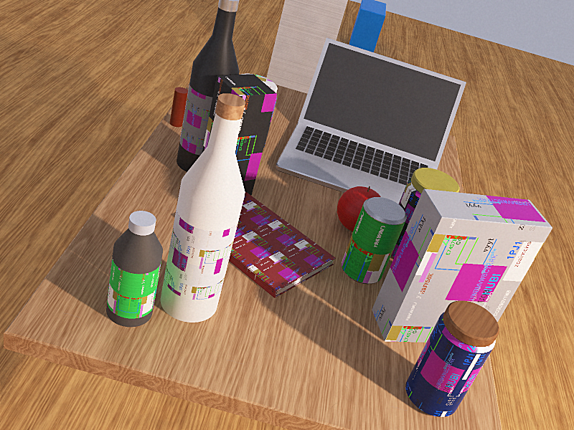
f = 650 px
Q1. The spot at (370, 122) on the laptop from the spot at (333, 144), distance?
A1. 10.3 cm.

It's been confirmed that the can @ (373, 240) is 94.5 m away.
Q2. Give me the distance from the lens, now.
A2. It looks closer to 94.5 cm, so I'd double-check that 94.5 m.

